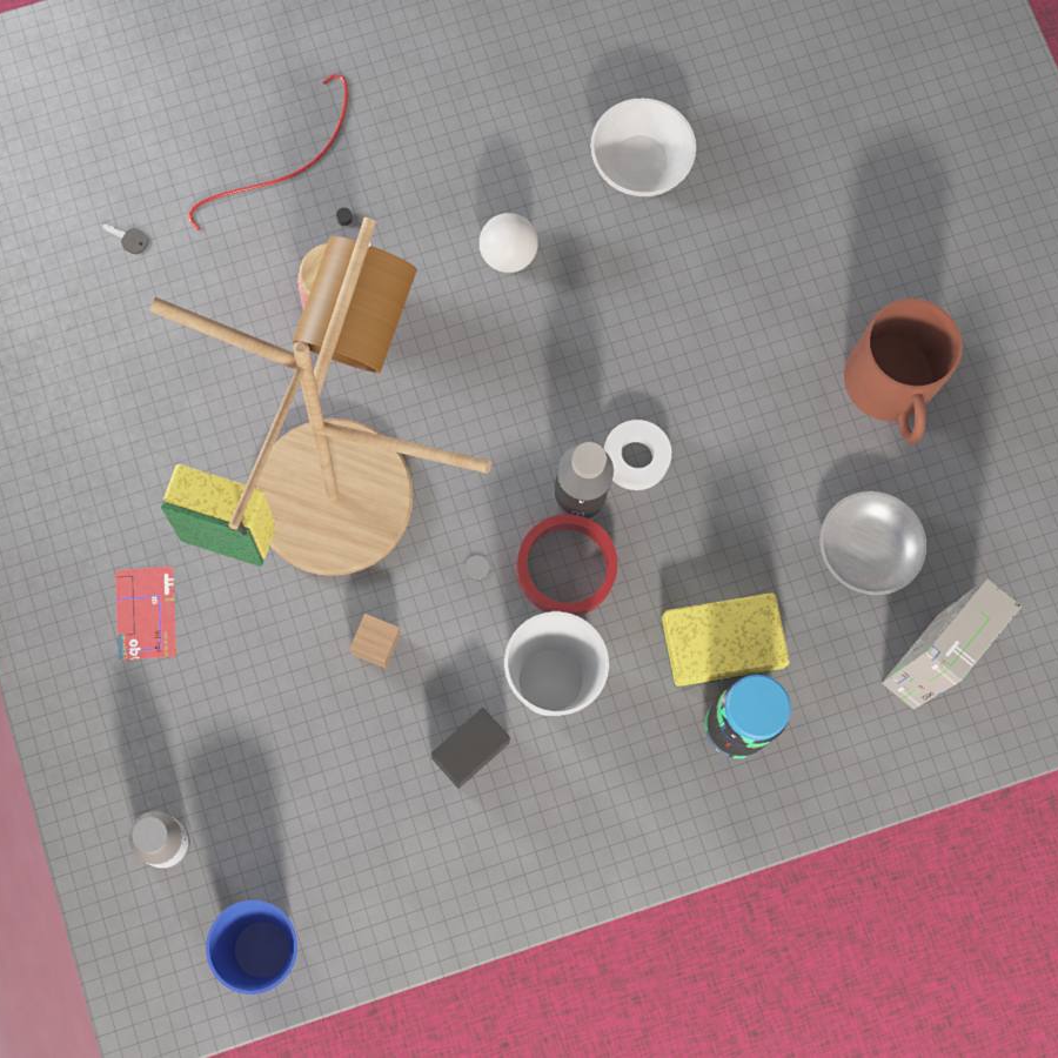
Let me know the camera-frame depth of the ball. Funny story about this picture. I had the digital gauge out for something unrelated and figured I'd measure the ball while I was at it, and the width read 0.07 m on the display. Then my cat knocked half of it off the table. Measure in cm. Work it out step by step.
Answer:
Actual size = 7.0 cm, as given
Edges: (480, 242), (537, 242)
Size in the image = 537 − 480 = 57 px
Focal length ≈ 1880 px
Depth = focal length × actual size / size in the image = 1880 × 7.0 / 57 = 230.9 cm
